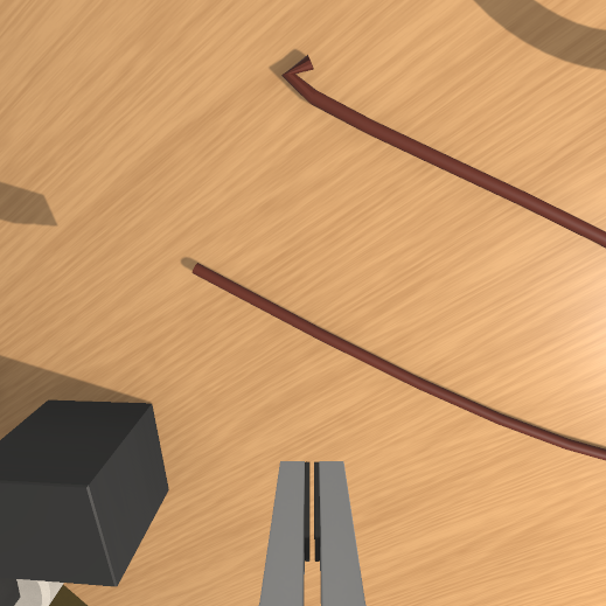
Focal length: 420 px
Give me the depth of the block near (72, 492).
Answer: In camera coordinates, the block near (72, 492) has a depth of 164 mm.
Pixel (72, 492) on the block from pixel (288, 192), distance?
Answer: As the crow flies, pixel (72, 492) on the block to pixel (288, 192) is 145 mm.
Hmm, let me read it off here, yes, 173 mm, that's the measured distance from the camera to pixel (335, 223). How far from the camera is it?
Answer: Seen from the camera, pixel (335, 223) lies at a depth of 173 mm.
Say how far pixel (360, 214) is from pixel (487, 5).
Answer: The vector from pixel (360, 214) to pixel (487, 5) has a length of 80 mm.
